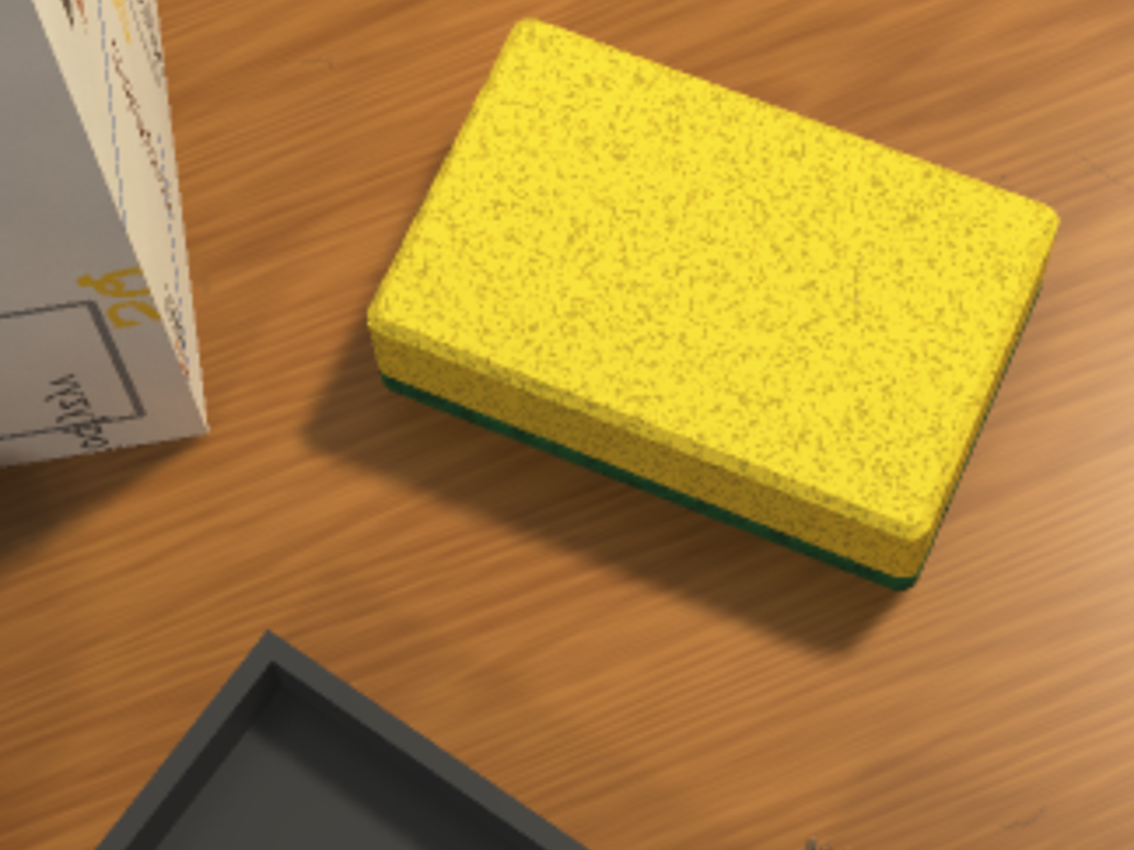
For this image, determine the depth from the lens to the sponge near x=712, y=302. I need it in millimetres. ~486 mm.
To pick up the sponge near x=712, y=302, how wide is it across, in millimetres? ~72 mm.
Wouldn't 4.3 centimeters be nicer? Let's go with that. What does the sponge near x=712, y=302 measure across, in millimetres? ~72 mm.
